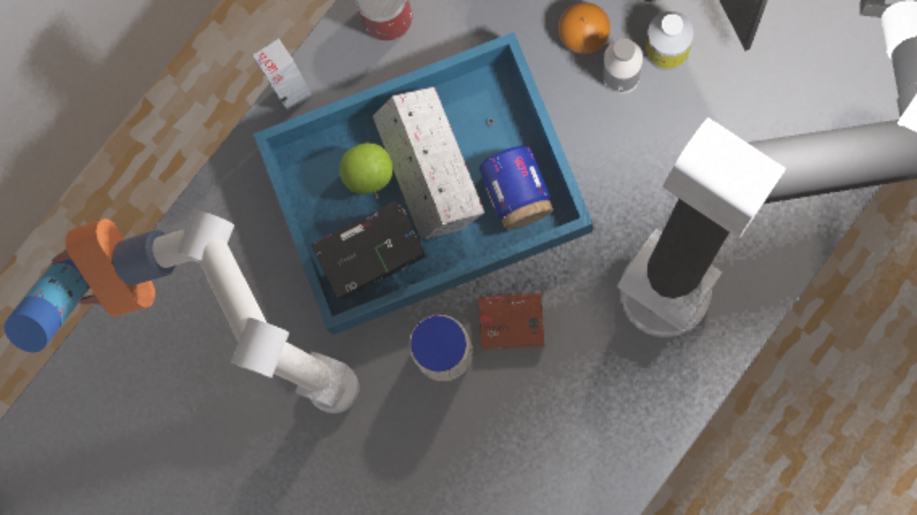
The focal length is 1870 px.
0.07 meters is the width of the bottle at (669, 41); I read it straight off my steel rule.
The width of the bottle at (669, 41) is 0.07 meters.
